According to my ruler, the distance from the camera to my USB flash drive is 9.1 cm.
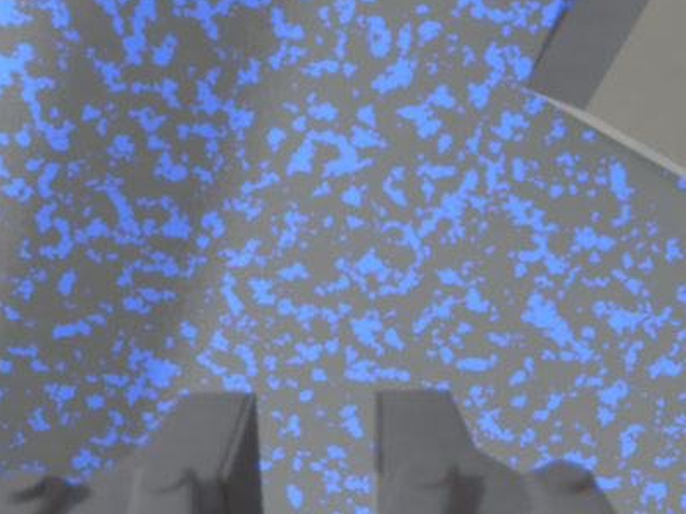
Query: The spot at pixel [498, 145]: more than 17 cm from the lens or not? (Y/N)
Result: Y
